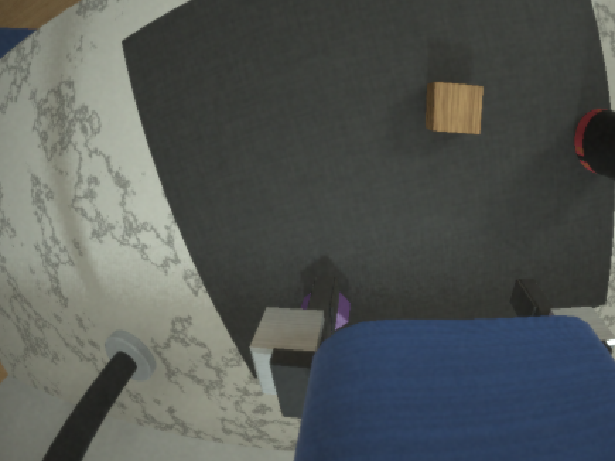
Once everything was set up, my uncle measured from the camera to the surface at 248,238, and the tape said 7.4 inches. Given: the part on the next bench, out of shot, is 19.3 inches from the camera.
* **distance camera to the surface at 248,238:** 7.4 inches.
